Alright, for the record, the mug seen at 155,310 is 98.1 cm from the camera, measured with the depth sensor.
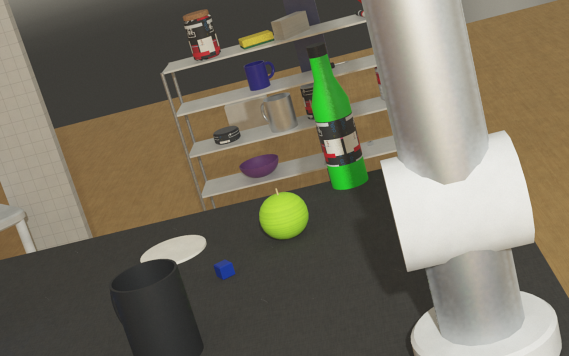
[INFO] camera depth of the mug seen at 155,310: 98.1 cm
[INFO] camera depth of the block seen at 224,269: 120.5 cm
